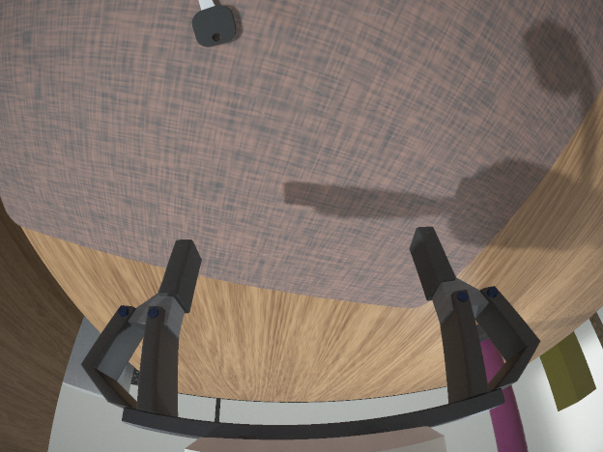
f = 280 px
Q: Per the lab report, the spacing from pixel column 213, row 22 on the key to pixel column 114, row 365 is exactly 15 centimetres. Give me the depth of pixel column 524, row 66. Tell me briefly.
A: That's 11 centimetres.
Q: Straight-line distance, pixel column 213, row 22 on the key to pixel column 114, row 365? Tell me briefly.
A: Straight line: 15 centimetres.
